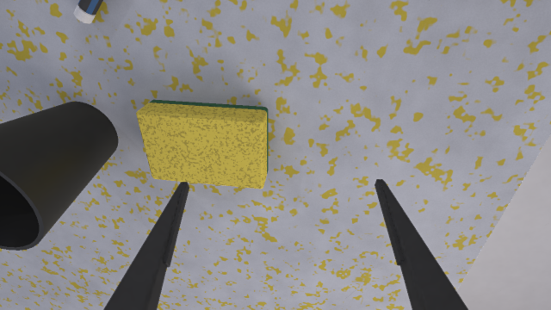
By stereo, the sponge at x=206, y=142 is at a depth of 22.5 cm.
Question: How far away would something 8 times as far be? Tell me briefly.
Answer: Going by the figure you gave, it's 180 cm.

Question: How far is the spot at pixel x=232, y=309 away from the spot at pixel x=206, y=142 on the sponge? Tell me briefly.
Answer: Straight line: 26.7 cm.

